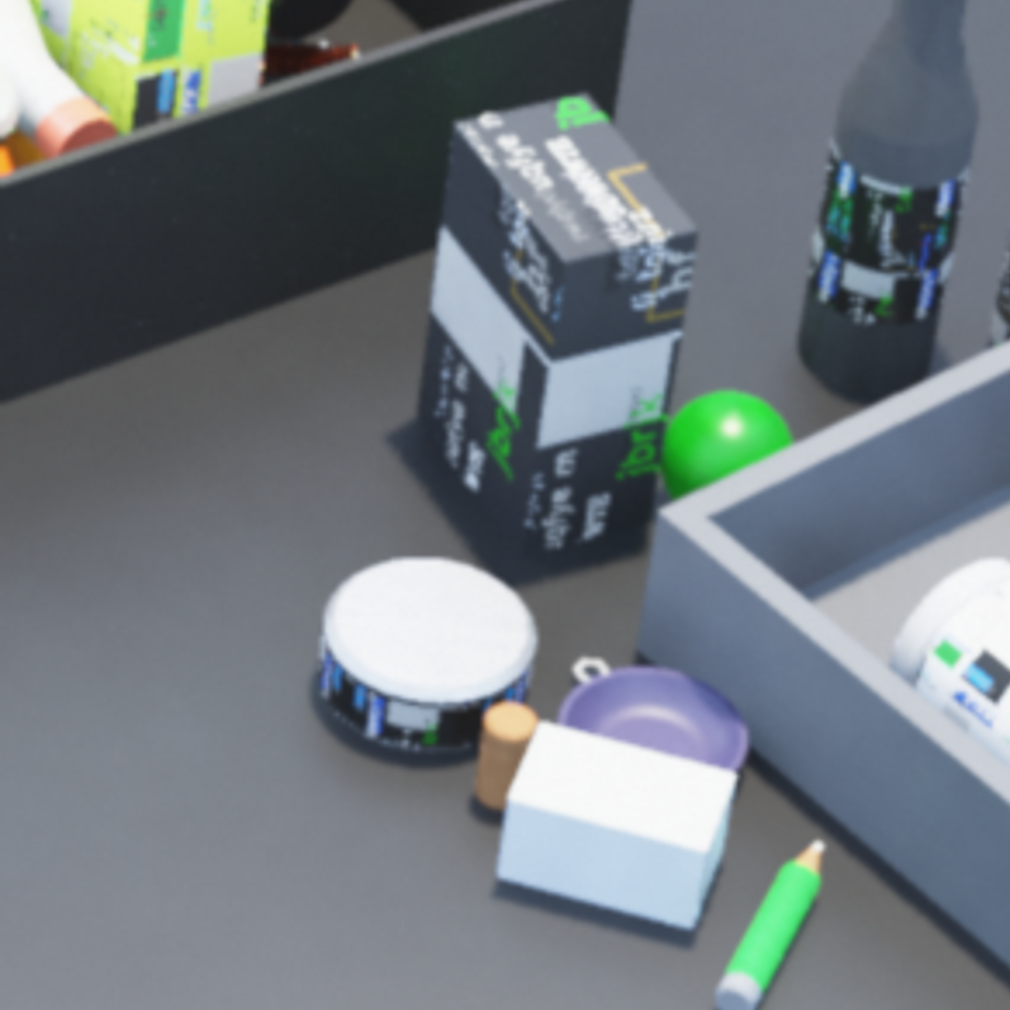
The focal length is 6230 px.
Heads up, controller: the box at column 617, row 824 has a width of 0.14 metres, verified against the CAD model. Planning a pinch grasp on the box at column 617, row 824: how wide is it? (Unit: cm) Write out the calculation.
Real size = 14.0 cm (your figure)
Answer: 14.0 cm
